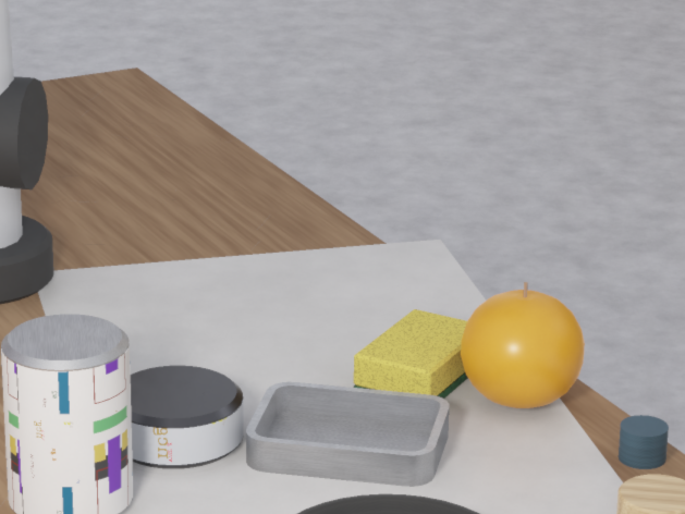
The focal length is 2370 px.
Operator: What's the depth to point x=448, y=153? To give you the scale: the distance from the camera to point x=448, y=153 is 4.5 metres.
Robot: 4.5 metres
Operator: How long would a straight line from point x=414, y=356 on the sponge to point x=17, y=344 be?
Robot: About 0.3 metres
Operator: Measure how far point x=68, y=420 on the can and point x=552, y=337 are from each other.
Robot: About 0.33 metres
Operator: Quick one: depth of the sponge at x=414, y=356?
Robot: About 1.57 metres
